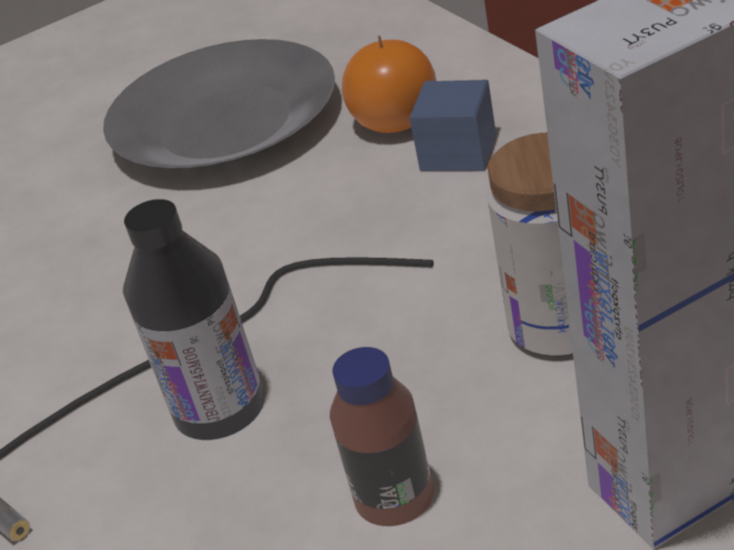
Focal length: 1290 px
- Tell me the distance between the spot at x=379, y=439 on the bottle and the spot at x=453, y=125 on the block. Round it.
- 34 cm
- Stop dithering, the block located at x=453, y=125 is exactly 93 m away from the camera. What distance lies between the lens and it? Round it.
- 93 m can't be right. It looks like about 93 cm.
